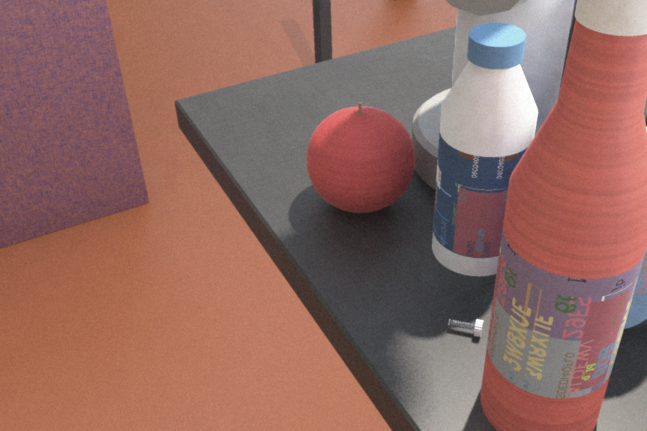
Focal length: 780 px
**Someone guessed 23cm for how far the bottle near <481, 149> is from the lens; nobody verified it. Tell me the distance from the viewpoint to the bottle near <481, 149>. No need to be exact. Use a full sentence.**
The bottle near <481, 149> has a depth from the camera of 43cm.

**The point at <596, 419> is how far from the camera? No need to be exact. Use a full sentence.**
Relative to the camera, the point at <596, 419> sits at a depth of 39cm.

